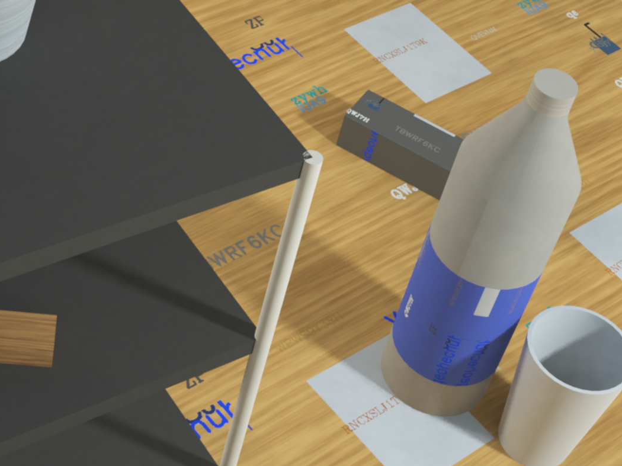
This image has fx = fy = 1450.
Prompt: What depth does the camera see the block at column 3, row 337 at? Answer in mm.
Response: 737mm from the camera.

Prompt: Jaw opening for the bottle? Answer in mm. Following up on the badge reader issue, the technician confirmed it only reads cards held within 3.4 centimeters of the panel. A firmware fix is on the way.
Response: 86mm or so.

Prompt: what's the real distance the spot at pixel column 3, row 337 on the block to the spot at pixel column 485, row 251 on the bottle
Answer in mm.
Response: I get 388mm.

